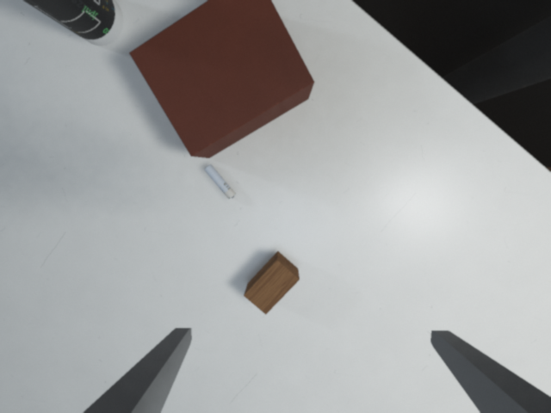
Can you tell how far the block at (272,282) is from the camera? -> 11.9 inches
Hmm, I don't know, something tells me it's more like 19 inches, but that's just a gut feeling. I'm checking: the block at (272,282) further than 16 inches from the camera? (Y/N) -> N
